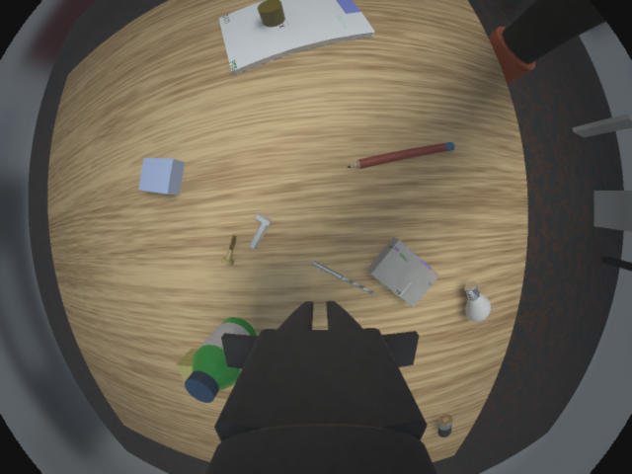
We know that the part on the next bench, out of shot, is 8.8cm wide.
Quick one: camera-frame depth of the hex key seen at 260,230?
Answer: The hex key seen at 260,230 sits about 22.7cm away.
